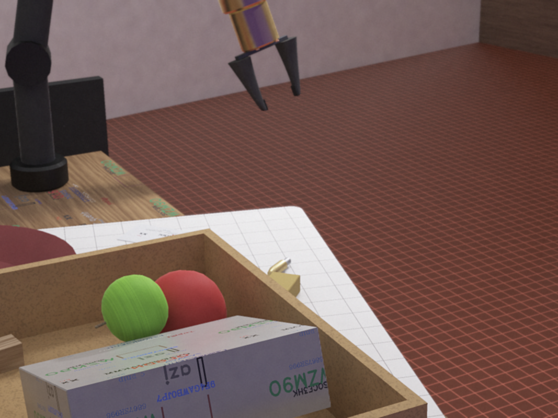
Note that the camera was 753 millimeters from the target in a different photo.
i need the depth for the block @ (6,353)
1001 millimeters
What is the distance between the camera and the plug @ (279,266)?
1204 millimeters
